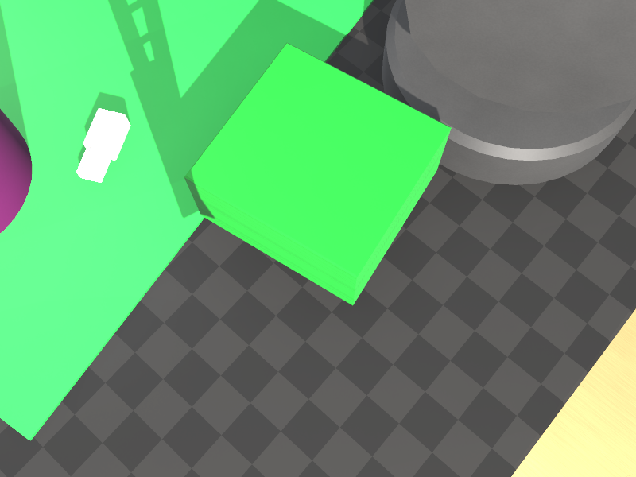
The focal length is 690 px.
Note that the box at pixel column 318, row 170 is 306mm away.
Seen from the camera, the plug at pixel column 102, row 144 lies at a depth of 350mm.
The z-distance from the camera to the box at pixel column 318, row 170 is 306mm.
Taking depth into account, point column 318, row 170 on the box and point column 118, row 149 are 118mm apart.
